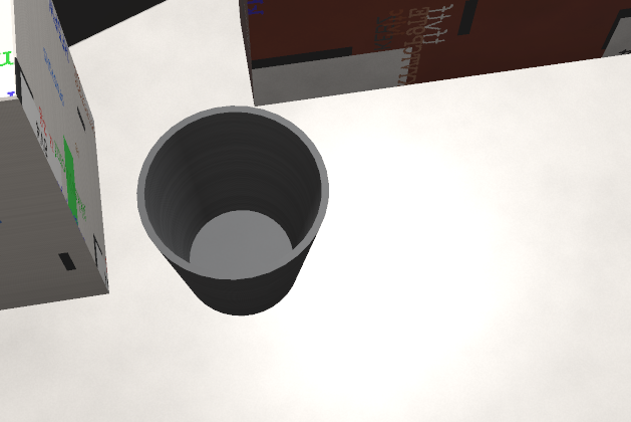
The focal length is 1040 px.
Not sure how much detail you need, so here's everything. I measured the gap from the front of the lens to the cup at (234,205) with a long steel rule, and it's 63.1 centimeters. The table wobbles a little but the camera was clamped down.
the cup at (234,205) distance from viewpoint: 63.1 centimeters.
